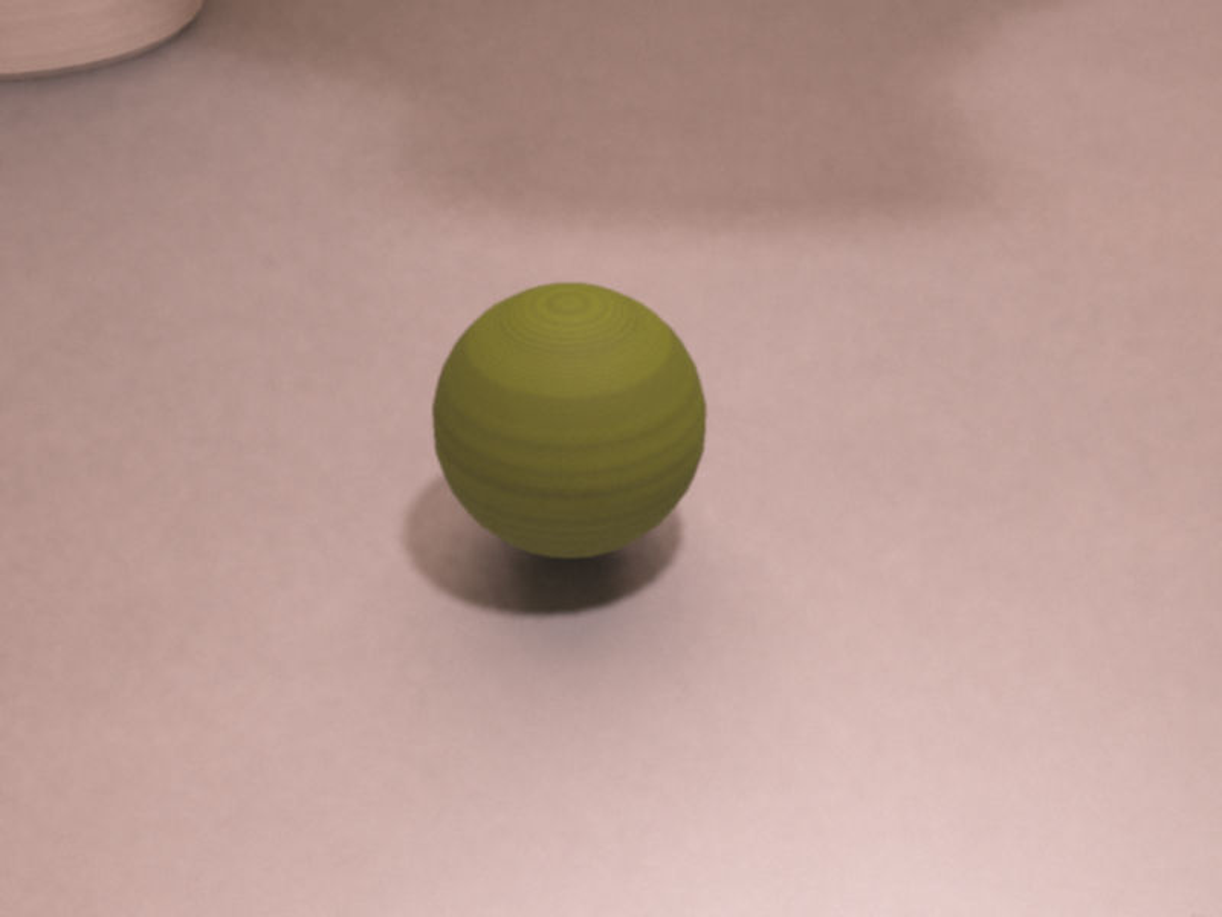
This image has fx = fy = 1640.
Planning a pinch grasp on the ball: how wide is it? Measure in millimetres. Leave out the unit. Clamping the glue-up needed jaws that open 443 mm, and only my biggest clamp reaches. 54
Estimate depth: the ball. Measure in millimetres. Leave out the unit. 312
